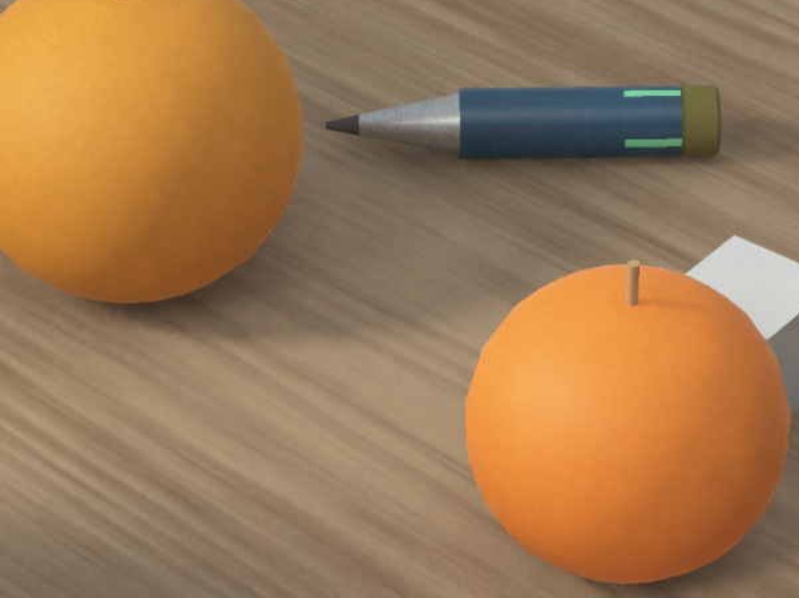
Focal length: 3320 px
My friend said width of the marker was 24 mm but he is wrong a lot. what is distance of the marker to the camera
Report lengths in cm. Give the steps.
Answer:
Physical size ≈ 1.8 cm
Opposite edges: (522, 88), (523, 157)
Apparent size = √((523 - 522)² + (157 - 88)²) = 69 px
Distance from the camera = focal length × physical size / apparent size = 3320 × 1.8 / 69 = 86.6 cm
